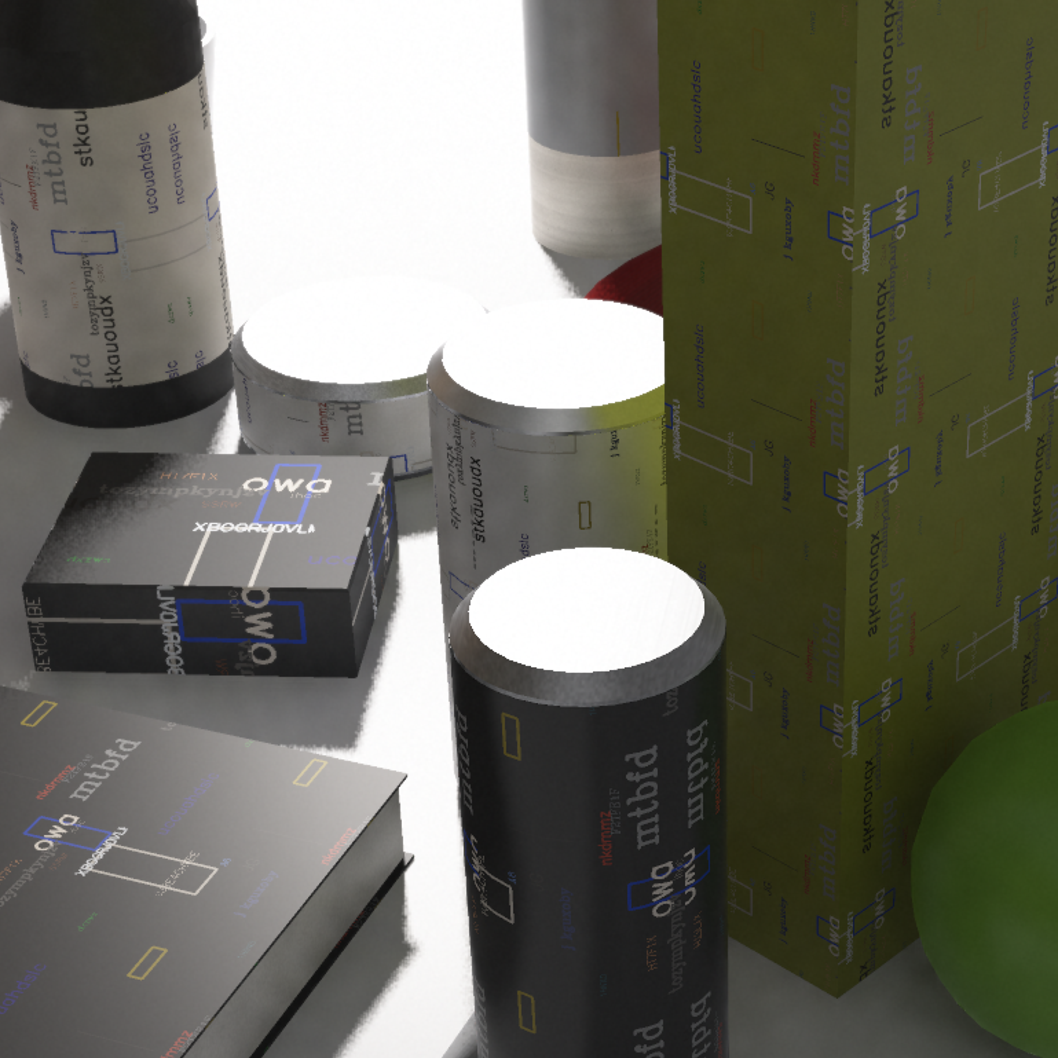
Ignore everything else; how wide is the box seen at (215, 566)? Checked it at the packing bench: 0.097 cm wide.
About 0.097m, going by the photo. Is 0.097 cm a typo?

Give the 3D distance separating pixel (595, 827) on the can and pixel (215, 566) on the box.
Roughly 0.257m

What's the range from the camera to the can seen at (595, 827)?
Roughly 0.502m

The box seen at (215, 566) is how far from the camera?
Roughly 0.726m

